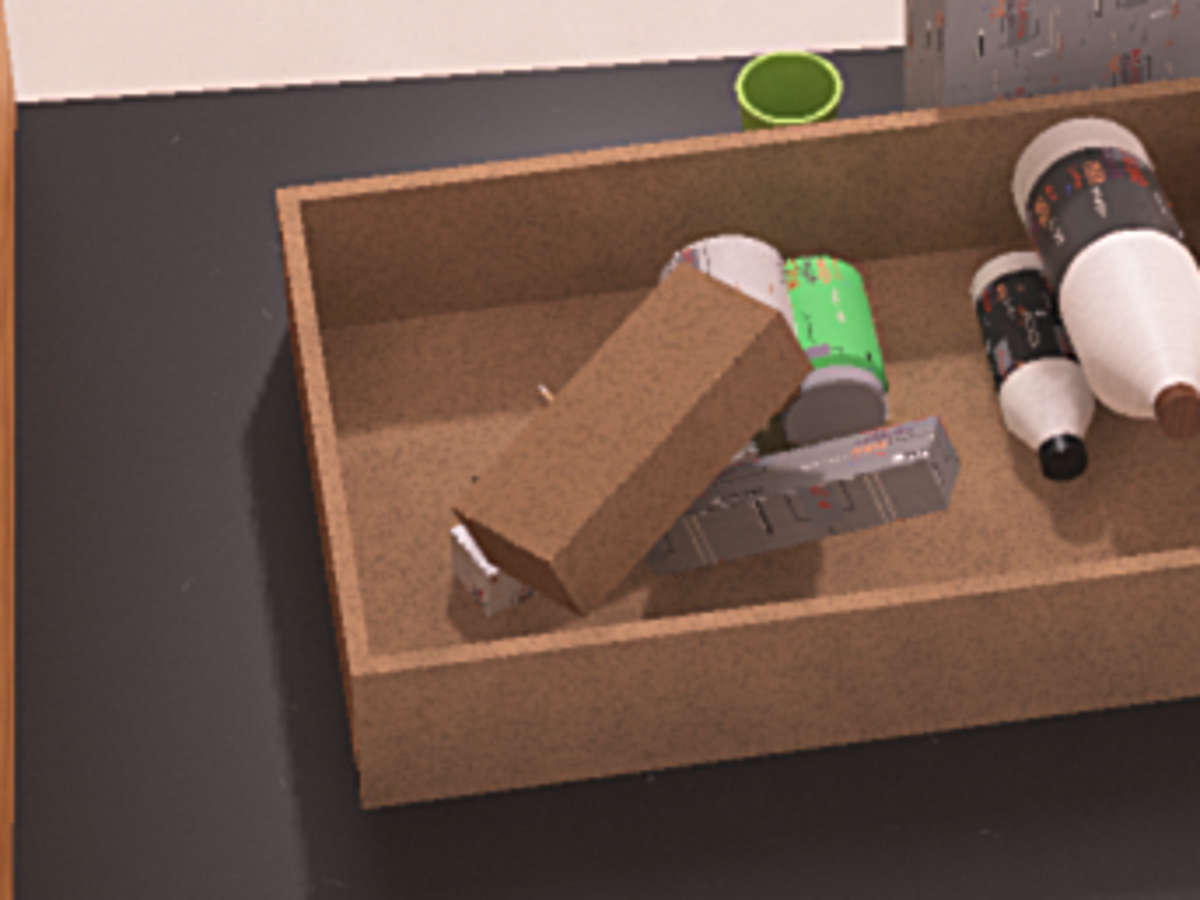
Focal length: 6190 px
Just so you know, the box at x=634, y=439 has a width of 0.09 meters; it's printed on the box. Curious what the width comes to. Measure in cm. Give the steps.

Real span = 9.0 cm (given)
So the width is 9.0 cm.
